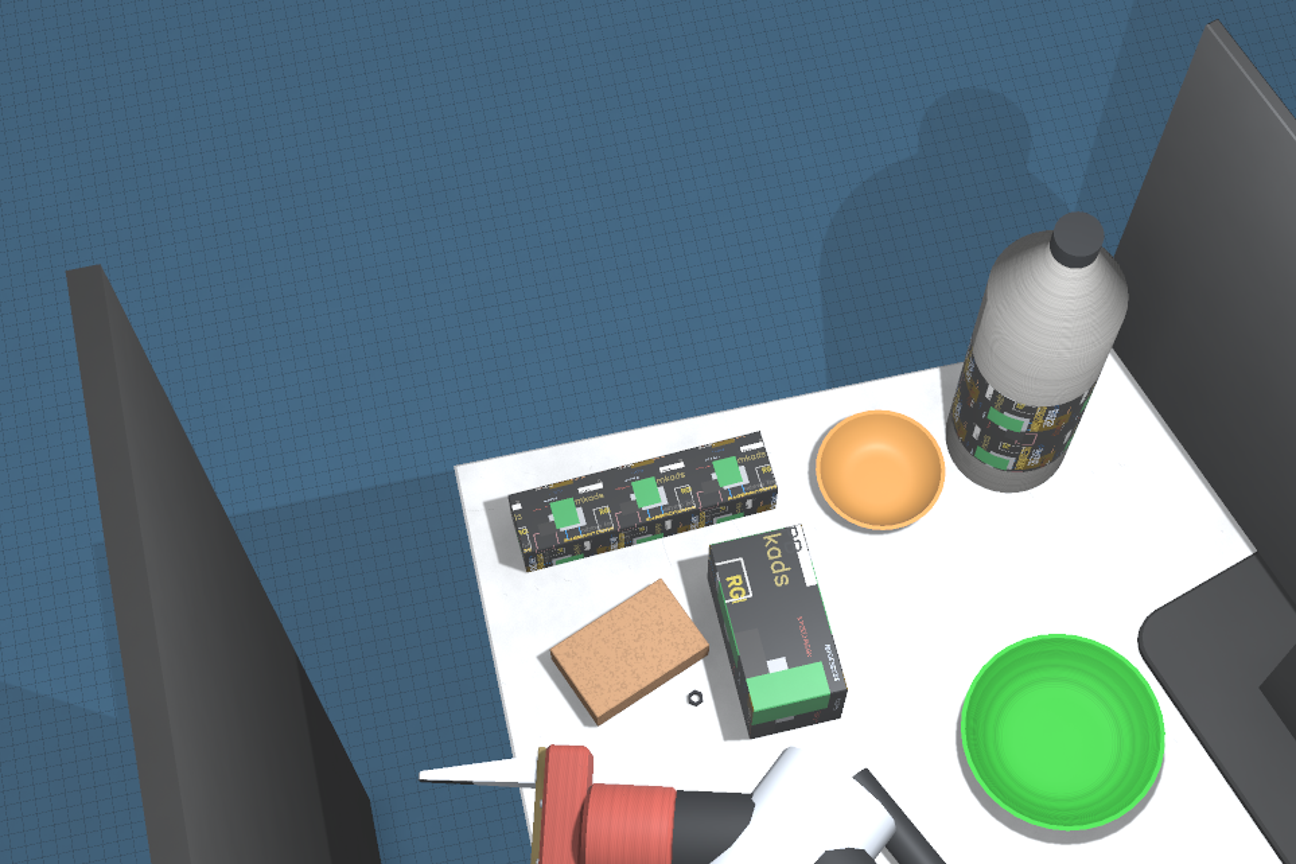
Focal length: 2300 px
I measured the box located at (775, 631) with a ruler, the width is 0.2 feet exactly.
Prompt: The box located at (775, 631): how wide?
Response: 0.2 feet

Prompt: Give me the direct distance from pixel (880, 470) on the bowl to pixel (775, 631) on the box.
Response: 0.5 feet

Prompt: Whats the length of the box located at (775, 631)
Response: 0.4 feet

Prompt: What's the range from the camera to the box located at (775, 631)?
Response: 4.4 feet

